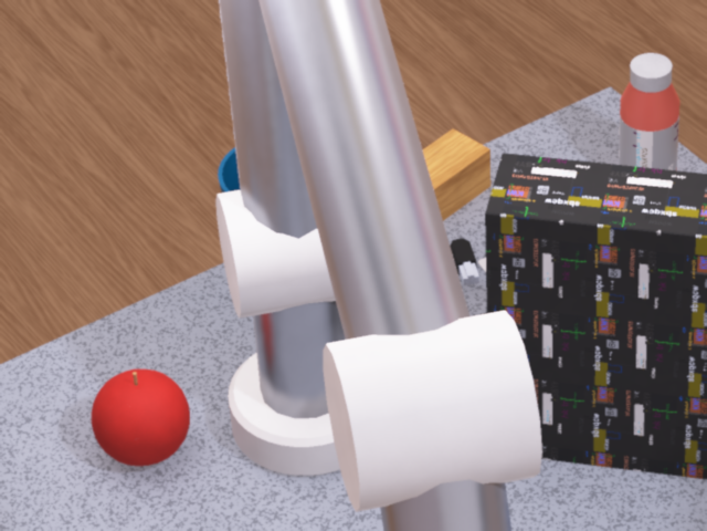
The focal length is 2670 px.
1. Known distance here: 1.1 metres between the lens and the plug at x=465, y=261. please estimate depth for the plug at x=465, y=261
1.1 metres
